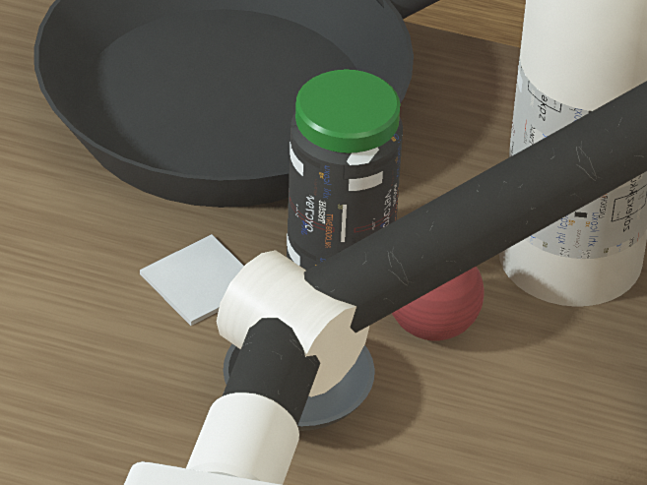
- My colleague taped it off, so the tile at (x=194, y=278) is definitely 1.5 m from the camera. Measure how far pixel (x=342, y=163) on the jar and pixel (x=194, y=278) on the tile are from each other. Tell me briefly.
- 0.13 m
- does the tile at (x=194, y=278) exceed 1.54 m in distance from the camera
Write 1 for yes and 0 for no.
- 0
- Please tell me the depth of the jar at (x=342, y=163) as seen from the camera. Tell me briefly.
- 1.42 m from the camera.
